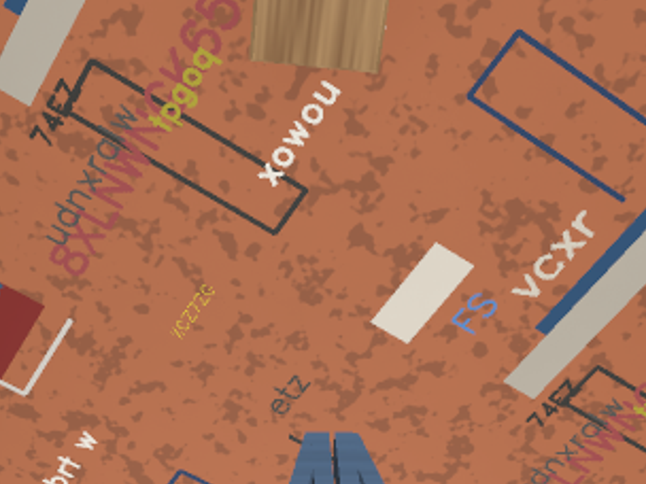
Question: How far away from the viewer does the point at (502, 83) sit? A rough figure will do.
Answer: approx. 0.25m

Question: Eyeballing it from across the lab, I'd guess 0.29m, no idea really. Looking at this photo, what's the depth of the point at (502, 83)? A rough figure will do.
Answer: approx. 0.25m

